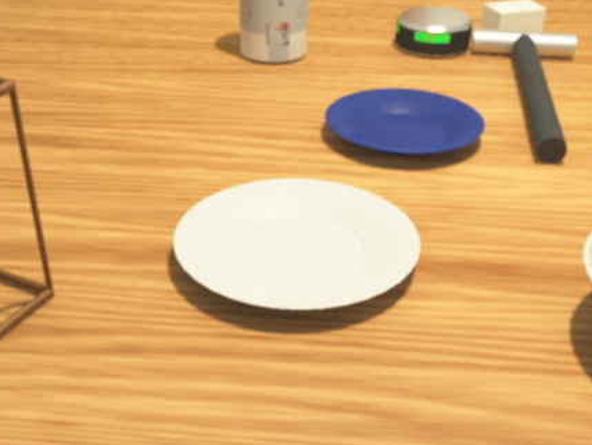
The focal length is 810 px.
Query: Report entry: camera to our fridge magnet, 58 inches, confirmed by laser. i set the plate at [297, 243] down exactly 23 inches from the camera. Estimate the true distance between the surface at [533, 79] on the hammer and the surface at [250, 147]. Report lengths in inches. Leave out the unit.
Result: 11.5
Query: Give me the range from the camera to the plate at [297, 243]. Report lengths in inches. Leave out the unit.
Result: 23
